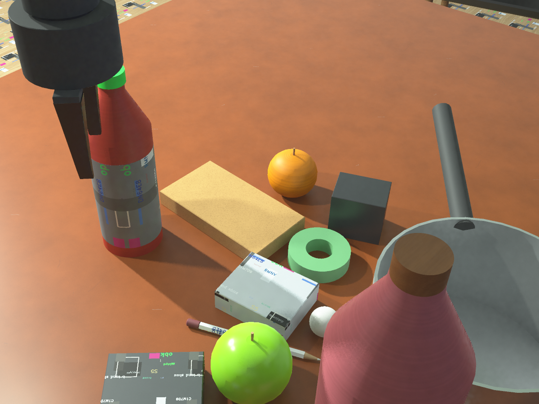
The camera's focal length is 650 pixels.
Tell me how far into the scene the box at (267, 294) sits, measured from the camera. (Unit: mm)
678 mm.
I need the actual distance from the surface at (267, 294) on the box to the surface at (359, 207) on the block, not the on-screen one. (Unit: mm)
156 mm.
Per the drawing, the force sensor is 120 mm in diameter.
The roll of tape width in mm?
70 mm.
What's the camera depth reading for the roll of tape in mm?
722 mm.
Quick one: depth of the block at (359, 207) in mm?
750 mm.
